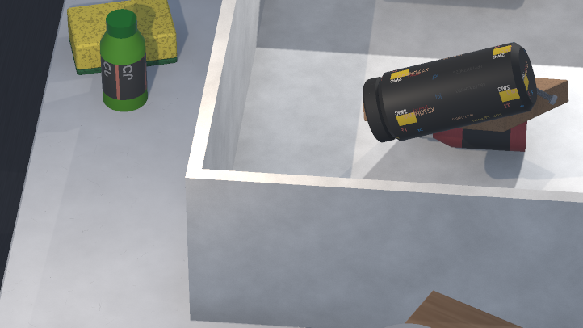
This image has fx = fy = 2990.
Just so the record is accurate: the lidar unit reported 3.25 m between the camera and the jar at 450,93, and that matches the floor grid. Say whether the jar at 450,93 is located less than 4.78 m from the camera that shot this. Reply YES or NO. YES
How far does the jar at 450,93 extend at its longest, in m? 0.19 m
